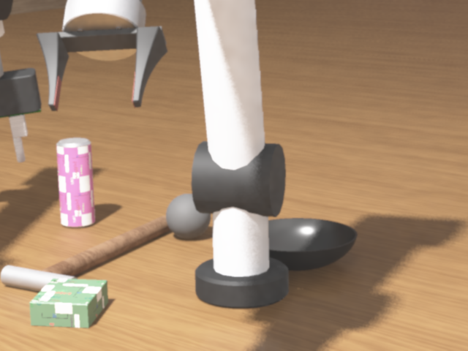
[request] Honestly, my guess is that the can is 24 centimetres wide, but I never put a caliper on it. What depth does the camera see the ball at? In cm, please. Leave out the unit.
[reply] 171
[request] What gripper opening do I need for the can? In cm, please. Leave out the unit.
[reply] 5
